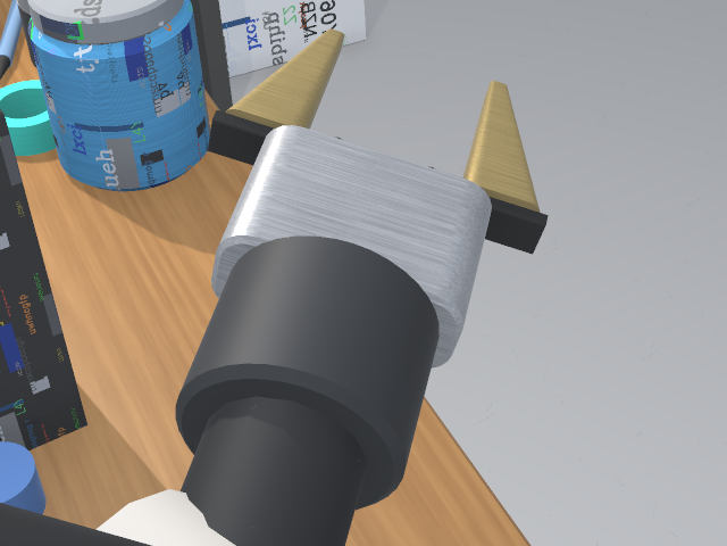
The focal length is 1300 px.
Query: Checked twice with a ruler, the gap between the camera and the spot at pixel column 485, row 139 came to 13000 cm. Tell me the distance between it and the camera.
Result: That 13000 cm doesn't fit this picture. I'd estimate 48 cm.
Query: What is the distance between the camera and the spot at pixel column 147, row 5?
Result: roughly 63.5 cm
